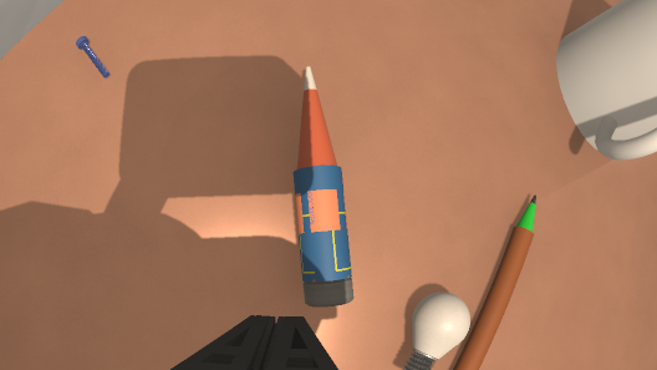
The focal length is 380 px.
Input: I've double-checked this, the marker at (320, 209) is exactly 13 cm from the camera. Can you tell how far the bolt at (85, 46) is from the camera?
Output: 13 cm
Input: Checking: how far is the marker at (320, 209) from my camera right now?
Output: 13 cm
